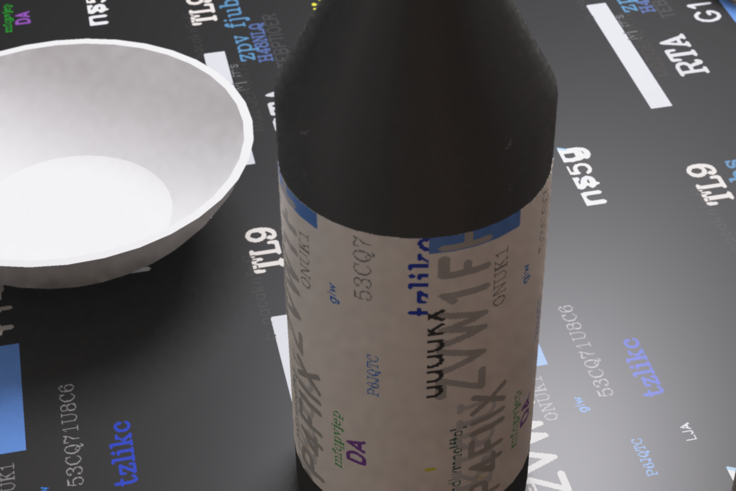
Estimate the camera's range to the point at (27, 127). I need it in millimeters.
547 mm
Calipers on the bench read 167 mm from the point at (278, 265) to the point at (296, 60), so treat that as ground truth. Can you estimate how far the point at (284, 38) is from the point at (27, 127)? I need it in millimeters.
116 mm
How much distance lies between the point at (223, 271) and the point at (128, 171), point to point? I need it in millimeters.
61 mm
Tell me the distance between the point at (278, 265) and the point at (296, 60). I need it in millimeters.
167 mm
